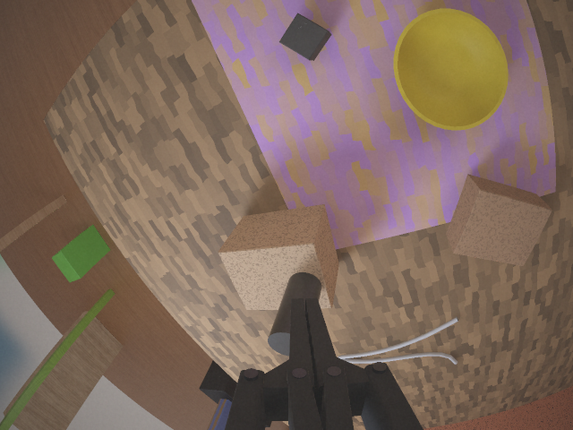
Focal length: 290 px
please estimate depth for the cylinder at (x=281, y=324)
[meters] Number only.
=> 0.19
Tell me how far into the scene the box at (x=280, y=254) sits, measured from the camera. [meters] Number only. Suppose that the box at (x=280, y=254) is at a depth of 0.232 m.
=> 0.232
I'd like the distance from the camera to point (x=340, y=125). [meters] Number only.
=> 0.234
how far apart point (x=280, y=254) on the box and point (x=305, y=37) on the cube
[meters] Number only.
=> 0.169
